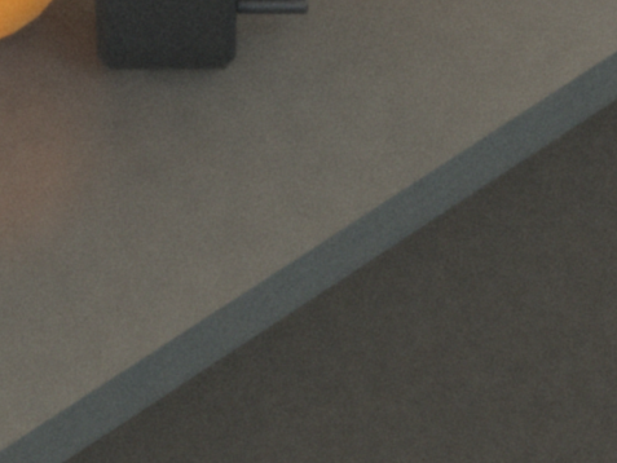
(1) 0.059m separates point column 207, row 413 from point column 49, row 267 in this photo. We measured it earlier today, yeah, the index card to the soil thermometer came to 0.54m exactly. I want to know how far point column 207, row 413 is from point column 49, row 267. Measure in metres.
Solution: 0.059
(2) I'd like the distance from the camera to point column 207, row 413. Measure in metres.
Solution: 1.02
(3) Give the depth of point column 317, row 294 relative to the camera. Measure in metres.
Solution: 1.051
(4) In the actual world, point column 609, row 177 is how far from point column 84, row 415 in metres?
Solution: 0.179
